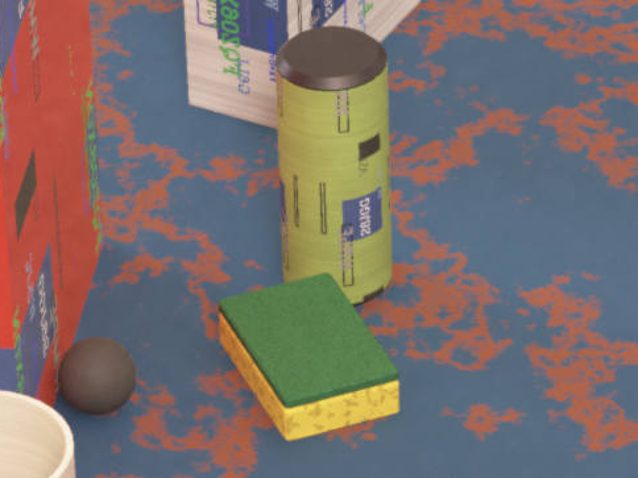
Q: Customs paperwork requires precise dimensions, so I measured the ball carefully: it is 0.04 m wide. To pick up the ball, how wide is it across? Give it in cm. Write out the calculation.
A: Real span ≈ 4.0 cm, as given
There's nothing to calculate: the width is 4.0 cm.
